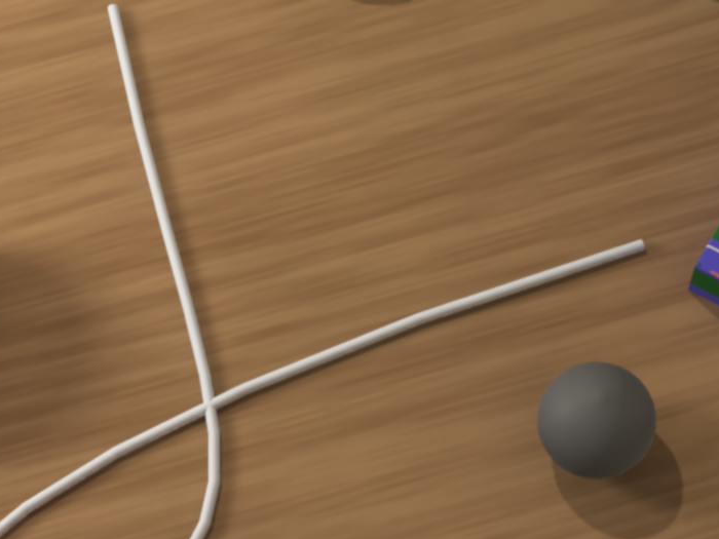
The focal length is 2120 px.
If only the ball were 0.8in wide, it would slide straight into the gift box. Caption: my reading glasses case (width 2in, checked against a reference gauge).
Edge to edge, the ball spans 1.6in.
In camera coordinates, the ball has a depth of 29.6in.
